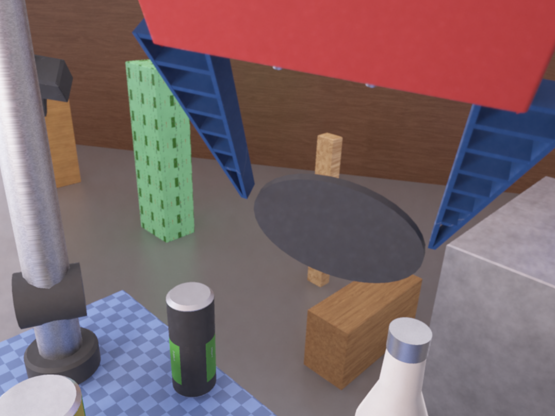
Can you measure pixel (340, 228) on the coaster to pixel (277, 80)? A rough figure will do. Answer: about 134 inches
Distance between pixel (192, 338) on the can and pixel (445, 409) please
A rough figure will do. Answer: about 45 inches
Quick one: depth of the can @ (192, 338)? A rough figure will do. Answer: about 21 inches
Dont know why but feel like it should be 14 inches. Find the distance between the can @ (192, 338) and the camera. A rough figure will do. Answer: about 21 inches
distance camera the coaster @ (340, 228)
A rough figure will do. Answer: about 11 inches
